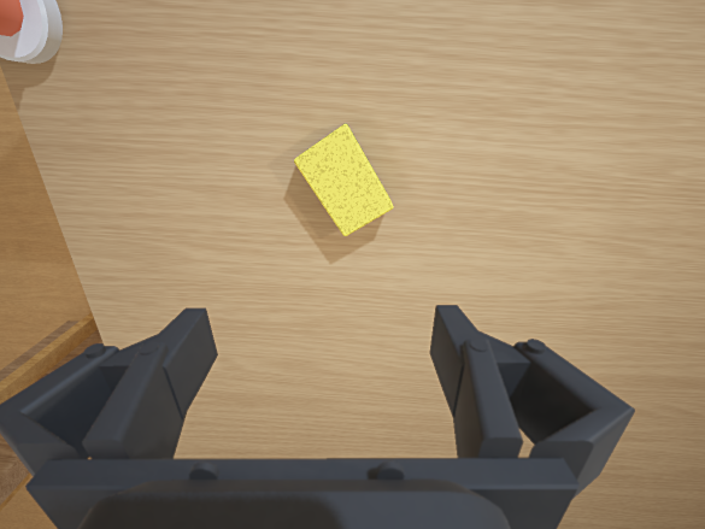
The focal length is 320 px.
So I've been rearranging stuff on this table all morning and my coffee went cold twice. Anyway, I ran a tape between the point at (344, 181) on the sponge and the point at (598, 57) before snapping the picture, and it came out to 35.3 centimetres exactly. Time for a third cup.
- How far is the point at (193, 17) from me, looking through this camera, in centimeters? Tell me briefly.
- 39.8cm.
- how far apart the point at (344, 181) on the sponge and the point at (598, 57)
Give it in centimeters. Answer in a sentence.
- The stated value is 35.3cm.
